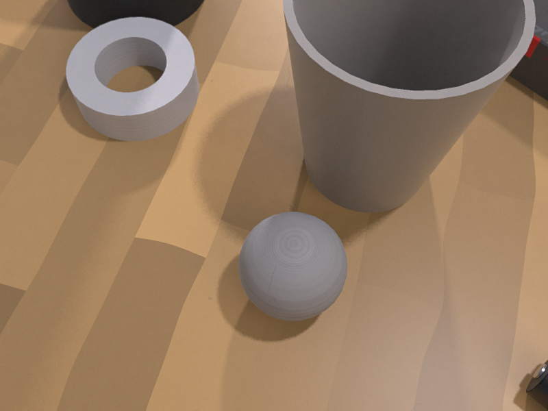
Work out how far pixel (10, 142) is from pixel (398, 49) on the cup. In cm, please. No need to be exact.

Around 17 centimeters.

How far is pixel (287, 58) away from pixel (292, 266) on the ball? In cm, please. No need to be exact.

Around 13 centimeters.

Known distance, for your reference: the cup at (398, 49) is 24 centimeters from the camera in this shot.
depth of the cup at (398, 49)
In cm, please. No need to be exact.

24 centimeters.

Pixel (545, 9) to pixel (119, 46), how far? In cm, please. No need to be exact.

Around 20 centimeters.

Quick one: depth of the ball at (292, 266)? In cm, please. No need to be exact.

Around 20 centimeters.

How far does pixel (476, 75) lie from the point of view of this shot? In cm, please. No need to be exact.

Around 21 centimeters.

